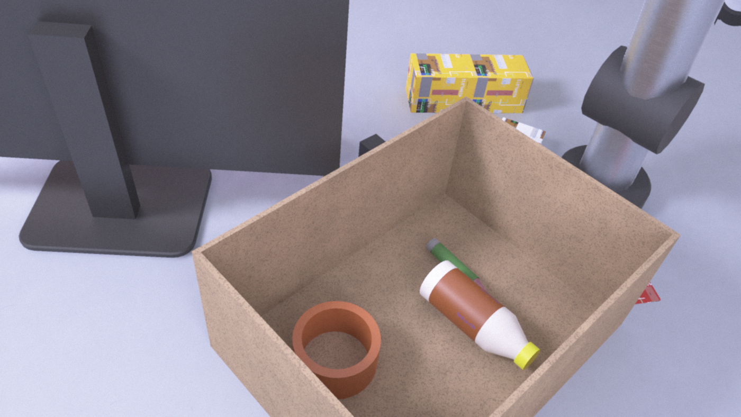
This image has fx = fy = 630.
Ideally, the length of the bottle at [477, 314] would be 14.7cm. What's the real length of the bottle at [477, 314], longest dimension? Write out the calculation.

Distance from the camera ≈ 72.0 cm
Endpoints: (429, 272), (532, 361)
Span in the image = √((532 − 429)² + (361 − 272)²) = 136 px
Real span = distance from the camera × span in the image / focal length = 72.0 × 136 / 630 = 15.5 cm
